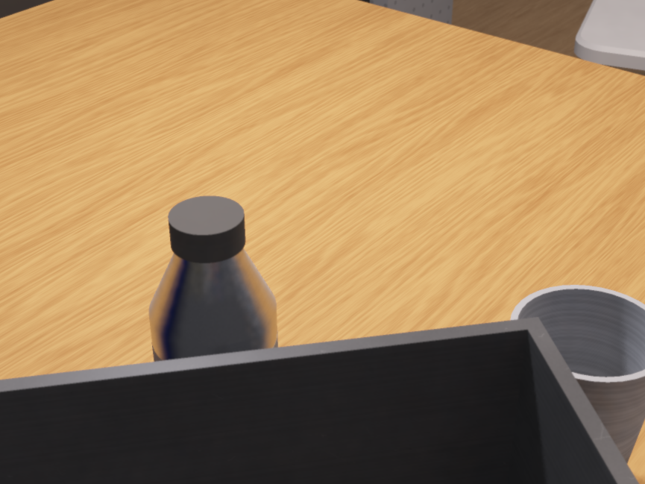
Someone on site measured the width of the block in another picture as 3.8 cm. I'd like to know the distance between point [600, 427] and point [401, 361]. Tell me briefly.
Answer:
7.7 cm
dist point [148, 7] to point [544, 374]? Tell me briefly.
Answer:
75.4 cm
